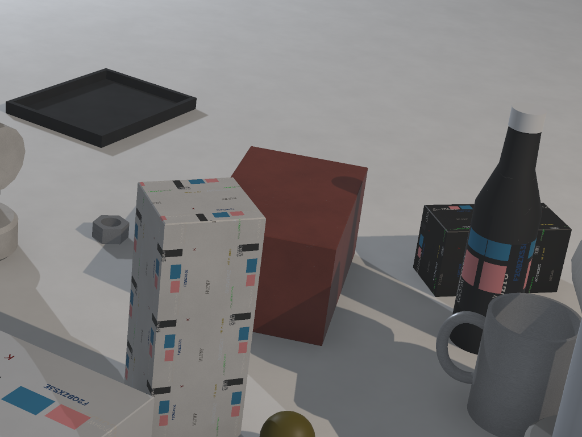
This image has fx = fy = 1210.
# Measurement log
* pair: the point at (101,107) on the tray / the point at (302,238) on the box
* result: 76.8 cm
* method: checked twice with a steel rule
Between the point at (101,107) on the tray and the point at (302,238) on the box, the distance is 76.8 cm.
